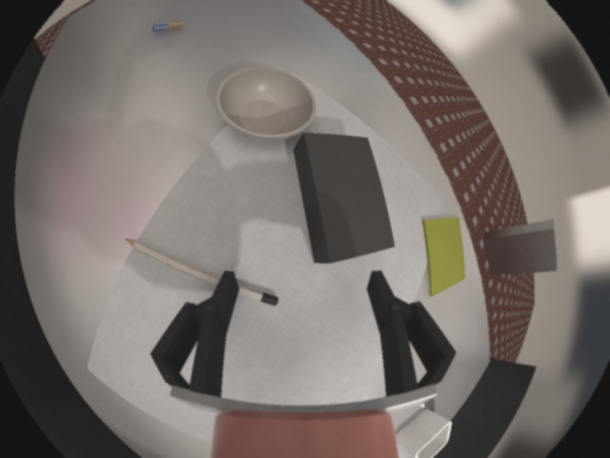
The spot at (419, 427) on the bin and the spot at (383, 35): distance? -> 289.8 cm
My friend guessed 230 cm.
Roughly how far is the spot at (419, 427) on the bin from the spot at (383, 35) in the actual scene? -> 289.8 cm
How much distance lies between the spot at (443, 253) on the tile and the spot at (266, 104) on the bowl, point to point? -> 28.3 cm
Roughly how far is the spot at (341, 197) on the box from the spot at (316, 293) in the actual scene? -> 8.5 cm
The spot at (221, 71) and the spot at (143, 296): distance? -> 24.4 cm
